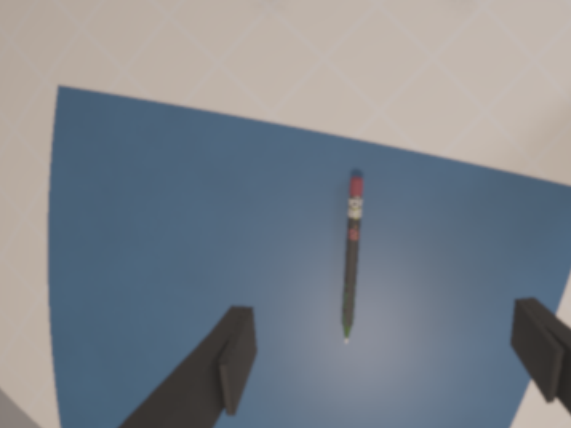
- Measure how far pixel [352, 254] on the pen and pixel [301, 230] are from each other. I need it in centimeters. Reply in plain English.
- About 3.7 cm, straight-line.
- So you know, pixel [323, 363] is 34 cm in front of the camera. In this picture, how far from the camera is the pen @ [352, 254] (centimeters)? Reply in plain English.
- Depth: 30.8 cm.
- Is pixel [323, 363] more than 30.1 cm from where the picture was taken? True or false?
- True.
